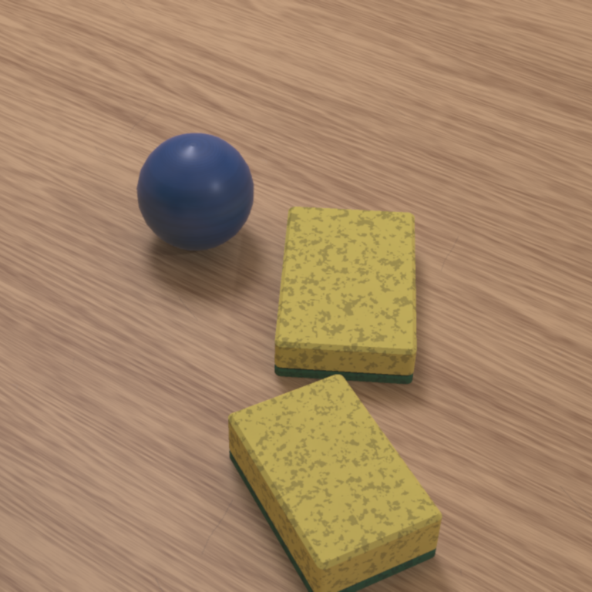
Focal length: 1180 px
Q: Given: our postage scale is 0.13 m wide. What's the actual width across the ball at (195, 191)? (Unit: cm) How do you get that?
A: Depth ≈ 65.7 cm
Opposite edges: (136, 191), (253, 191)
Apparent size = 253 − 136 = 117 px
True size = depth × apparent size / focal length = 65.7 × 117 / 1180 = 6.5 cm
